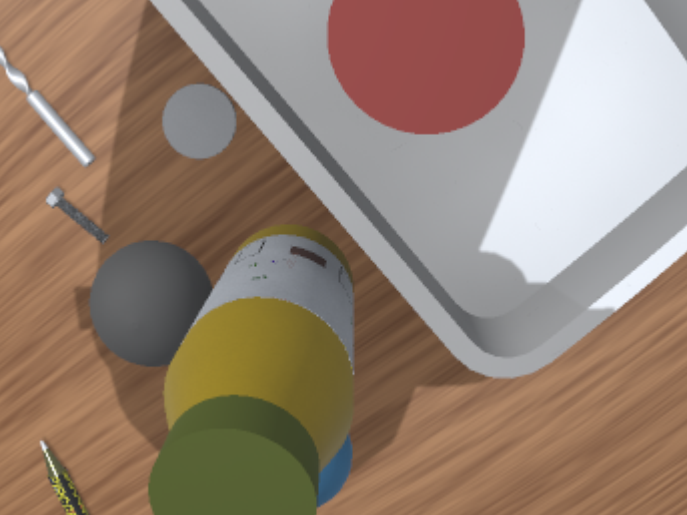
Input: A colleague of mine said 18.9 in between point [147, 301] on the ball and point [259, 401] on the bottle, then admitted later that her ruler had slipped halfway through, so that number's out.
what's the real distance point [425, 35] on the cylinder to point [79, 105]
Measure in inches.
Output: 4.6 in
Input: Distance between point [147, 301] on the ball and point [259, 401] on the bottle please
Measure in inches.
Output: 3.5 in
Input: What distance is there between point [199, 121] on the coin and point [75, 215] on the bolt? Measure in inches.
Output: 2.1 in
